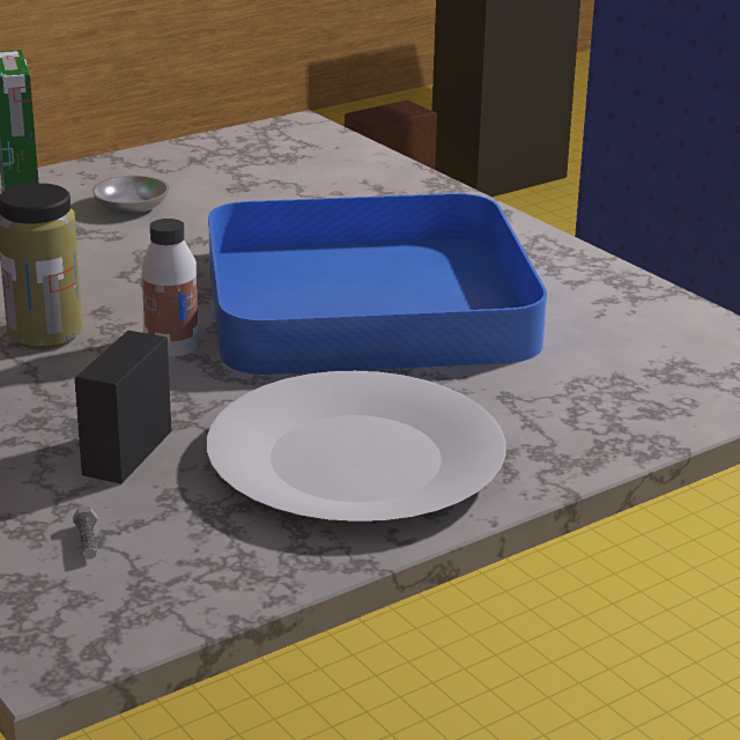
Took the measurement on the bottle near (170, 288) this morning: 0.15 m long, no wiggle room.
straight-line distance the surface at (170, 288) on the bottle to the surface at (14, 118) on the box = 0.43 m
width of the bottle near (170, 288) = 0.06 m
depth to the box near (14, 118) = 2.02 m
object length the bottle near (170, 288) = 0.15 m
